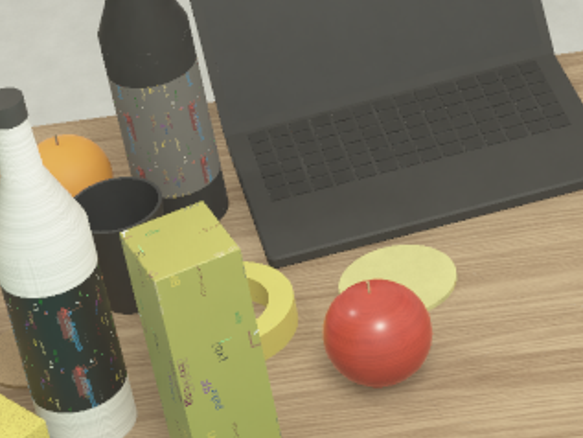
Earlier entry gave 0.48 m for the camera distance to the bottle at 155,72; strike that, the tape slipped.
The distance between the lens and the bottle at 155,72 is 2.26 m.
